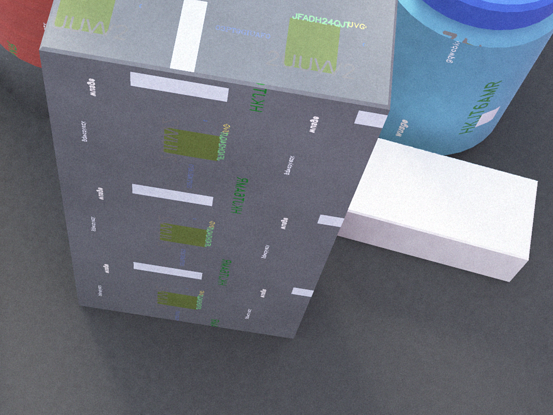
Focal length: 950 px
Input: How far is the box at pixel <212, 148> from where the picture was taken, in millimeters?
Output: 275
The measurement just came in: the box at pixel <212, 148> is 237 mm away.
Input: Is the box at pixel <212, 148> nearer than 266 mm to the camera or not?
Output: Yes
